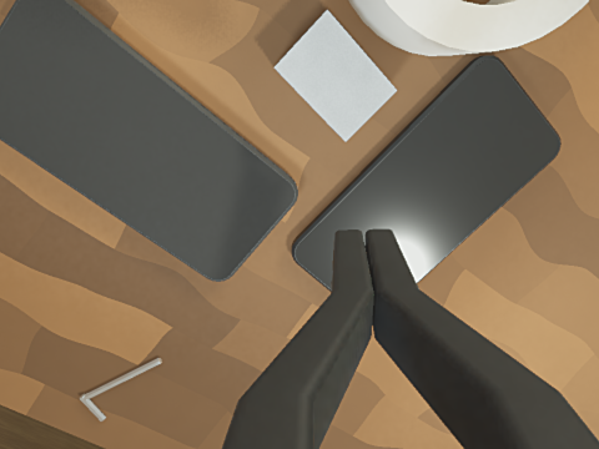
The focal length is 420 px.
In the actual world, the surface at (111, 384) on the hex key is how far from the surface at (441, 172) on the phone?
22.9 cm
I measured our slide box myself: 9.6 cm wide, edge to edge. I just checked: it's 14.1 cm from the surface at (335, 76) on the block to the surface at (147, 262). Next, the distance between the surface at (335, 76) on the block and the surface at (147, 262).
14.1 cm
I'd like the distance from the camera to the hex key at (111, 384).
25.7 cm
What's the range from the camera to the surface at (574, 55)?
21.1 cm
